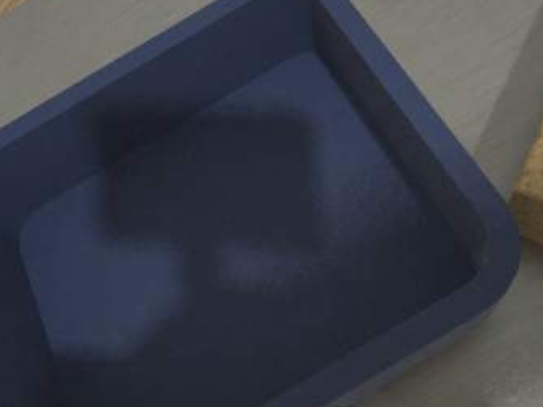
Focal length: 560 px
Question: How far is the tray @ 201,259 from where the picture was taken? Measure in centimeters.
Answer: approximately 18.5 cm

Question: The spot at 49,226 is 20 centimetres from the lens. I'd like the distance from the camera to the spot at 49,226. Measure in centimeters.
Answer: 20 cm

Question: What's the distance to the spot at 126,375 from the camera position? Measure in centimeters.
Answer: approximately 17.5 cm

